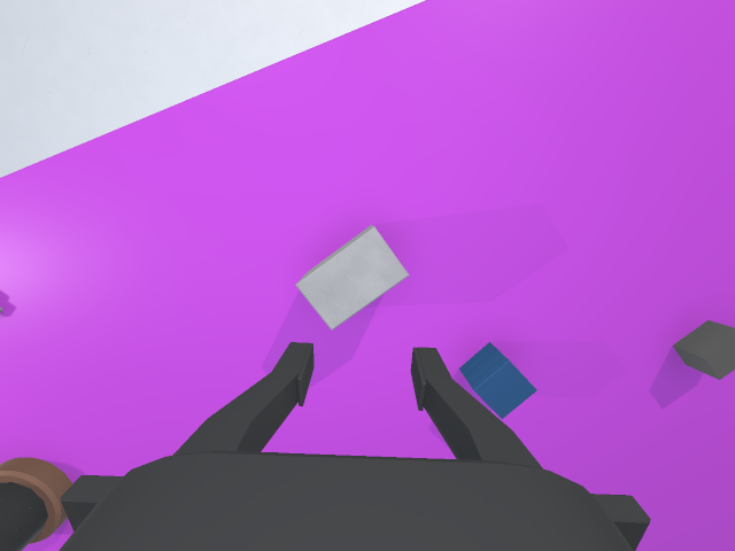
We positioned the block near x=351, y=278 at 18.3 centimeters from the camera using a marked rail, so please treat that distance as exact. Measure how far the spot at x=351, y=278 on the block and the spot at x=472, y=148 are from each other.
13 centimeters

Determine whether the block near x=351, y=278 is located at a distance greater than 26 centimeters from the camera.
No

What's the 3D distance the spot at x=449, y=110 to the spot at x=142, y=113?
98.2 centimeters

